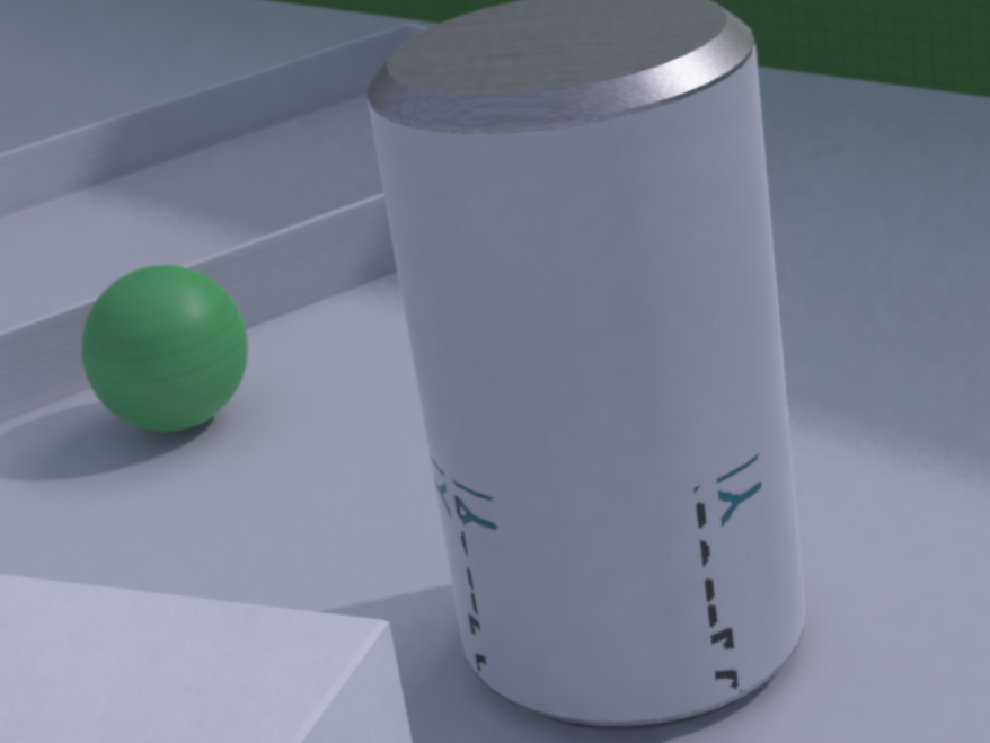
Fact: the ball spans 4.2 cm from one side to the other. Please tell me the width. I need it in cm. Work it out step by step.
True size = 4.2 cm (your figure)
Answer: 4.2 cm
